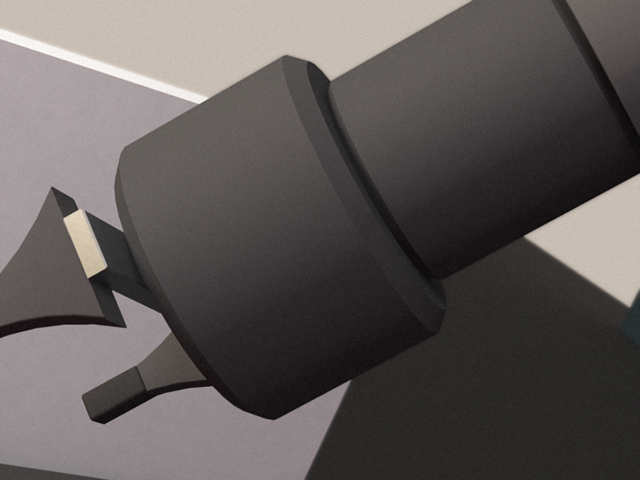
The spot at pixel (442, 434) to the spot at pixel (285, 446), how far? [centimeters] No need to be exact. around 257 cm
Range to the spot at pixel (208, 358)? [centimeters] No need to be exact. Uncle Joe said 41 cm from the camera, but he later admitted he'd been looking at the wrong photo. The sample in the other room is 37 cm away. around 40 cm
